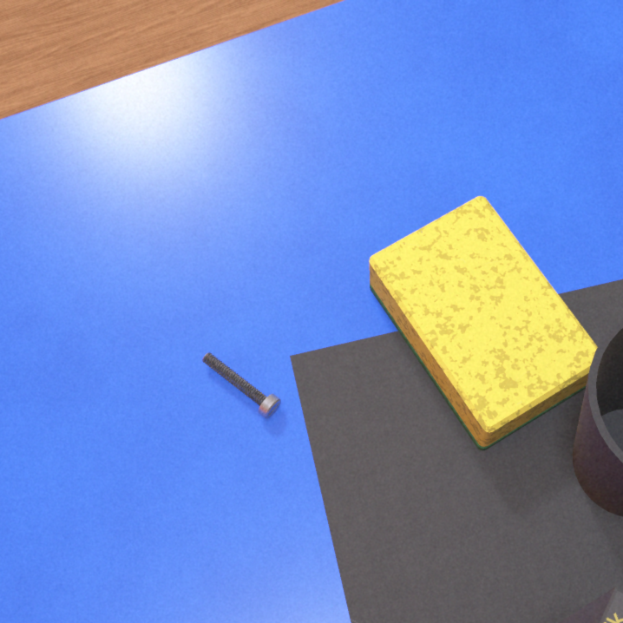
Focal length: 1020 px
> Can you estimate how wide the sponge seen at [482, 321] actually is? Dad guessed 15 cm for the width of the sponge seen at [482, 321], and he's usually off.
~7 cm
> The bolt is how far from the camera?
~47.7 cm
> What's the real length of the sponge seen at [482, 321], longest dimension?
~10.3 cm
